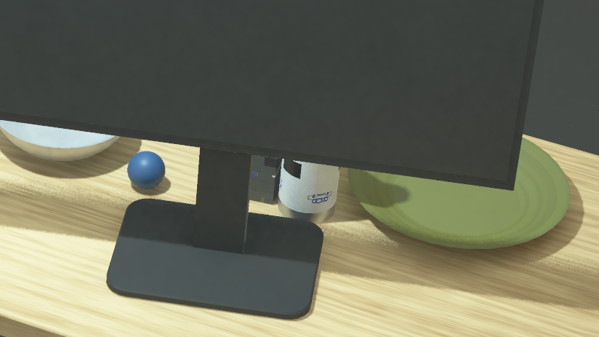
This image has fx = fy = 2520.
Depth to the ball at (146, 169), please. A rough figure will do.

2.8 metres

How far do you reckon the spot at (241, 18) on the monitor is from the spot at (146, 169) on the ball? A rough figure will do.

0.3 metres

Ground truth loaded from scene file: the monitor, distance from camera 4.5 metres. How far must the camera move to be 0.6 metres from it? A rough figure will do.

3.9 metres

